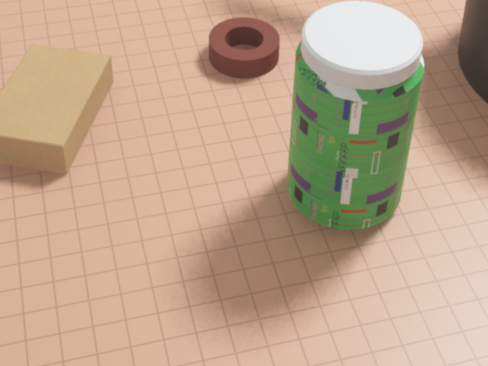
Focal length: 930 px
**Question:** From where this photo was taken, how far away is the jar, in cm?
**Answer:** Approximately 56 cm

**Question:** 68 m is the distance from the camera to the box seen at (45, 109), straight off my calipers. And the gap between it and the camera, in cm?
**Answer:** That 68 m doesn't fit this picture. I'd estimate 68 cm.

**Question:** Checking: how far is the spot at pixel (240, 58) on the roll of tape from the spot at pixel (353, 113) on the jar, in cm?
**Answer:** Approximately 20 cm

